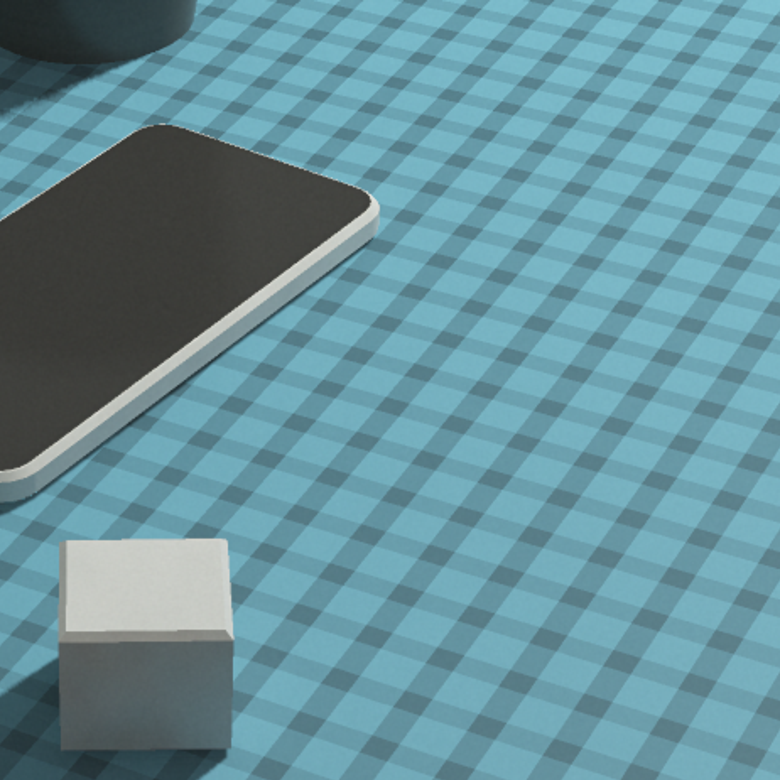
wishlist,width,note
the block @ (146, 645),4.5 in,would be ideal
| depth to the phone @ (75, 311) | 26.3 in |
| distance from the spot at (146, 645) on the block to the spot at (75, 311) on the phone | 5.7 in |
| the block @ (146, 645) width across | 1.2 in |
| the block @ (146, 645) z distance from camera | 21.4 in |
